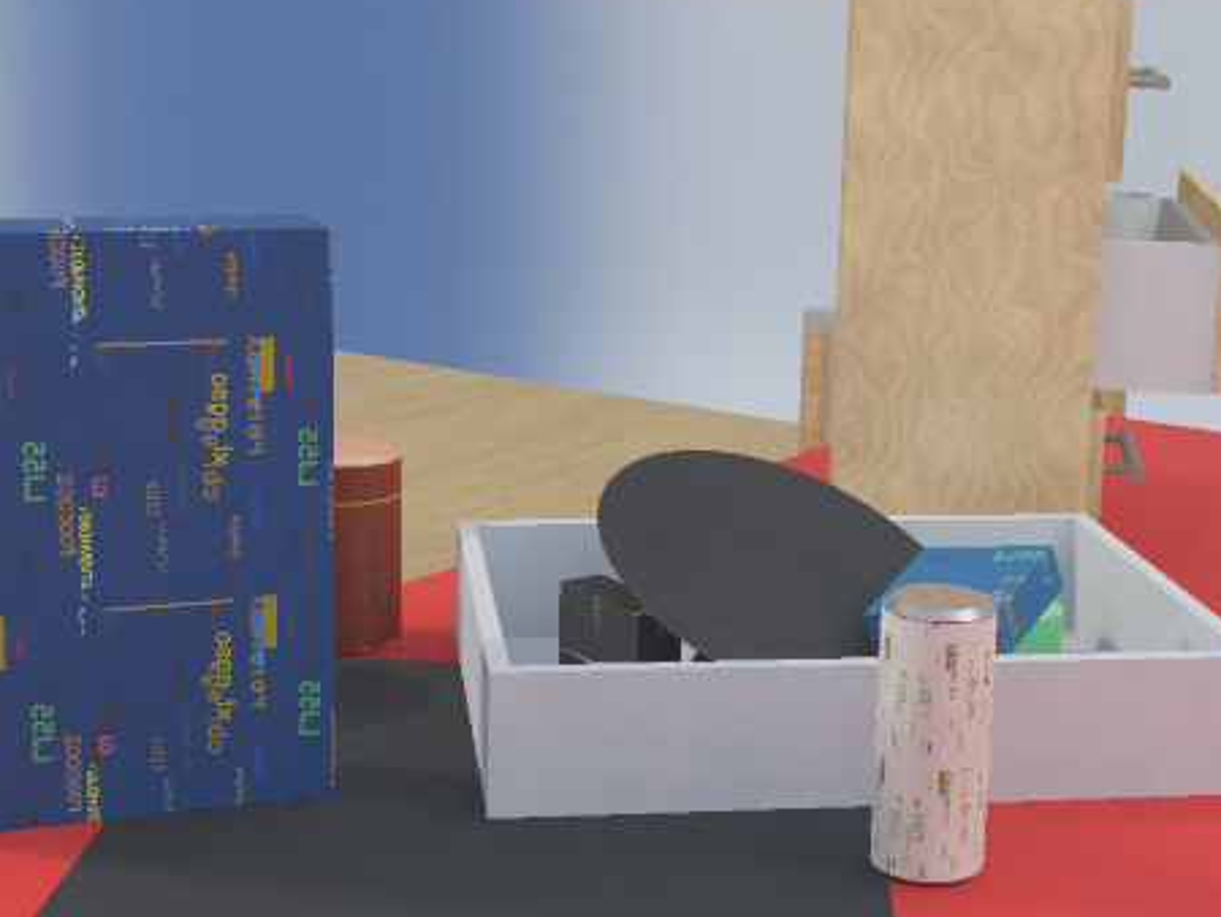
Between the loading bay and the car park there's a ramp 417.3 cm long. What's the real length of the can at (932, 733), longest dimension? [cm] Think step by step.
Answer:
Depth ~ 106.6 cm
Endpoints: (923, 885), (941, 584)
Apparent size = sqrt((941 - 923)**2 + (885 - 584)**2) = 302 px
Focal length ~ 2310 px
Actual size = depth * apparent size / focal length = 106.6 * 302 / 2310 = 13.9 cm
